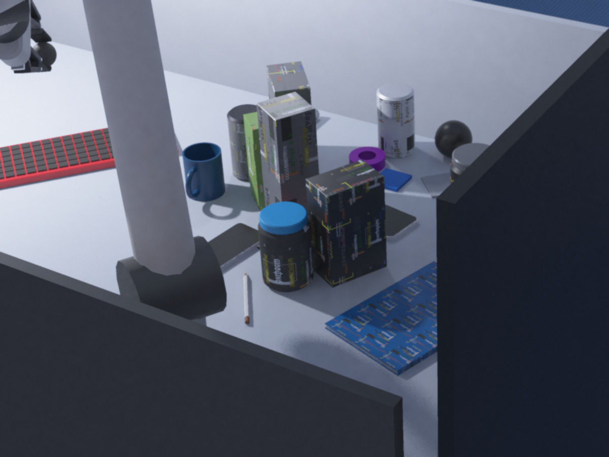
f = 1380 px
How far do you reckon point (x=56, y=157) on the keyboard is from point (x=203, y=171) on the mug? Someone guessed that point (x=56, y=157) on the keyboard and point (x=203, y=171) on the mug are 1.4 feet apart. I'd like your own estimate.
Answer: Approximately 1.1 feet
